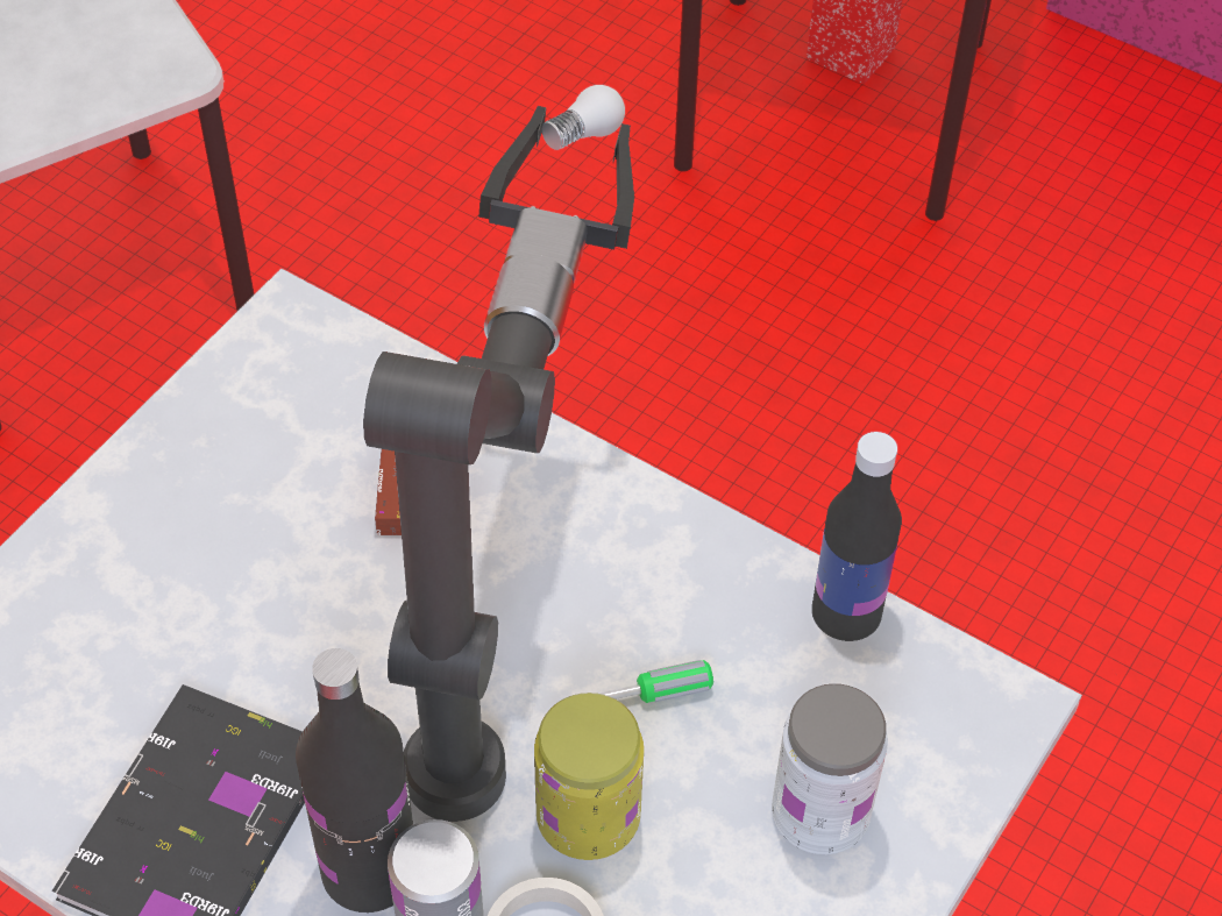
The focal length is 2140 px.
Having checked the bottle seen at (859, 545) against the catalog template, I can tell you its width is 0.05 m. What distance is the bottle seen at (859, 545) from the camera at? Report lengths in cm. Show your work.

Actual span = 5.0 cm, as given
Edges: (824, 529), (896, 543)
Span in pixels = sqrt((896 - 824)**2 + (543 - 529)**2) = 73 px
Distance from the camera = focal length * actual span / span in pixels = 2140 * 5.0 / 73 = 146.6 cm
